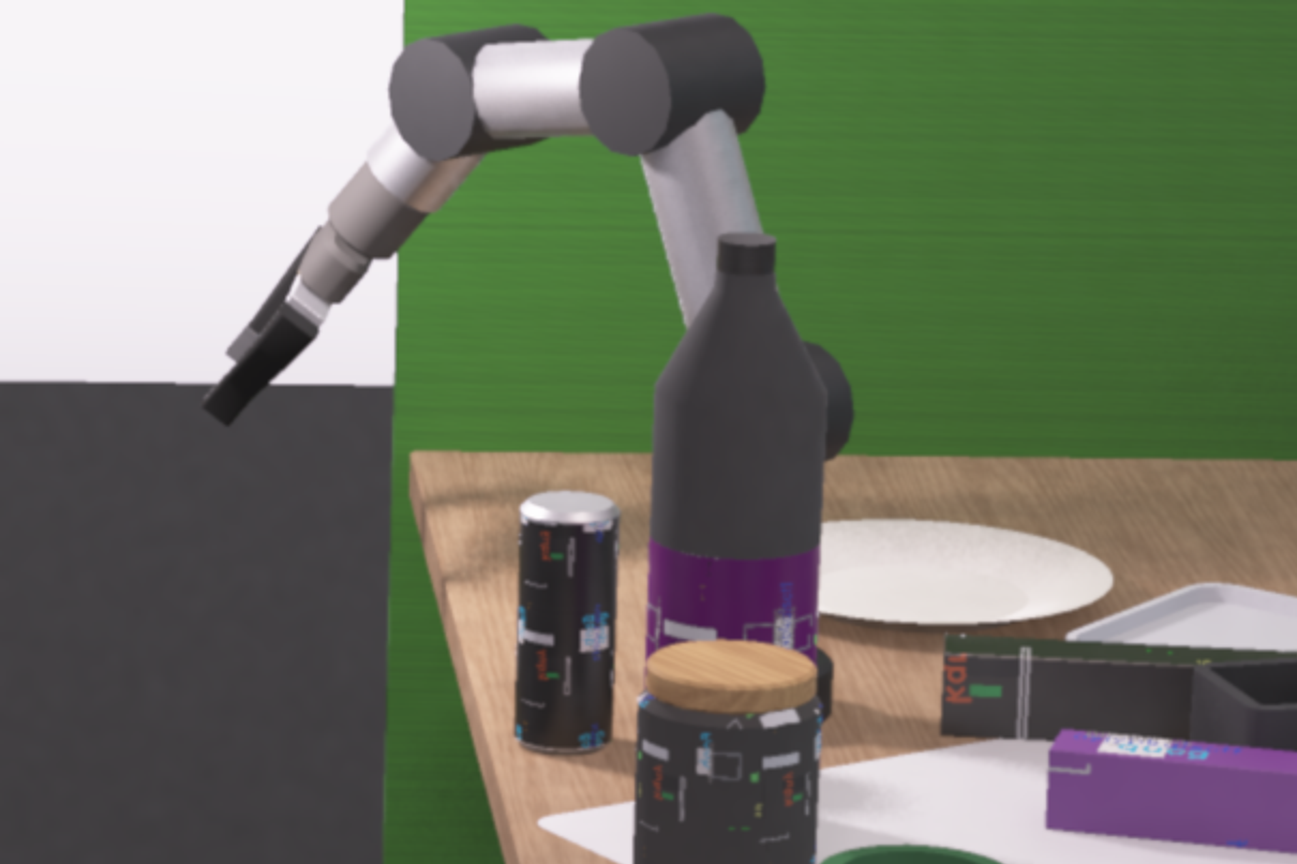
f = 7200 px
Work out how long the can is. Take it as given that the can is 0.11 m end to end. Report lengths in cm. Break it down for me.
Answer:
Real size = 11.0 cm (given)
So the length is 11.0 cm.
